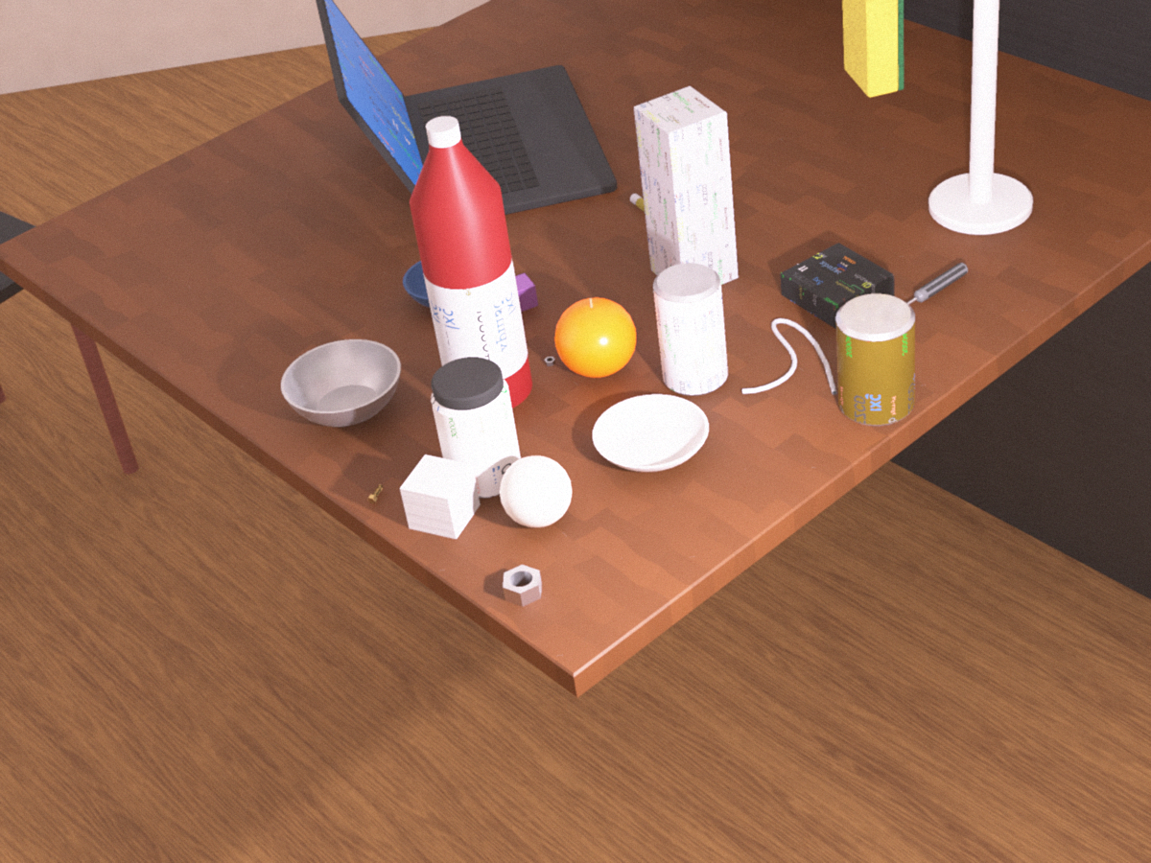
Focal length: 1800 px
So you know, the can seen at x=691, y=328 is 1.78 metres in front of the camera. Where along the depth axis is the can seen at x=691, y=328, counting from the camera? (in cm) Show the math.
Distance = 178.0 cm (from the question)
There's nothing to calculate: the depth is 178.0 cm.
